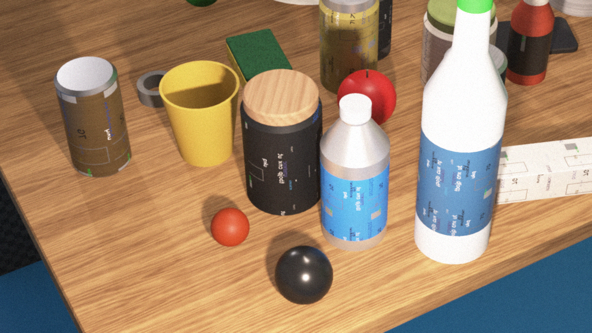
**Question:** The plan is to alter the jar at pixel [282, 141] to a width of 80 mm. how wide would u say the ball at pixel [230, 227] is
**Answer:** Width-wise, the ball at pixel [230, 227] comes in at 38 mm.

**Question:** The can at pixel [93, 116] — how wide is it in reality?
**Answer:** Edge to edge, the can at pixel [93, 116] spans 65 mm.

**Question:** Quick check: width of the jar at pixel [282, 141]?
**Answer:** The width of the jar at pixel [282, 141] is 77 mm.

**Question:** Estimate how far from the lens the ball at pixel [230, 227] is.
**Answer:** The camera is separated from the ball at pixel [230, 227] by 1069 mm.

